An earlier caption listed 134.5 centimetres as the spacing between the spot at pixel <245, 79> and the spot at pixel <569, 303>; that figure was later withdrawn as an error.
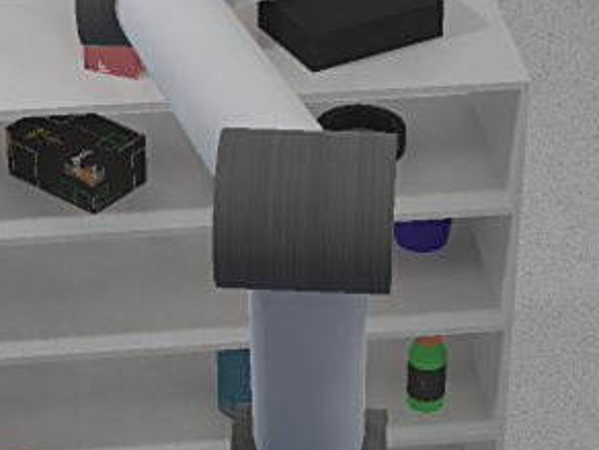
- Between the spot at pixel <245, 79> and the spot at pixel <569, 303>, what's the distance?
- approx. 203.3 centimetres
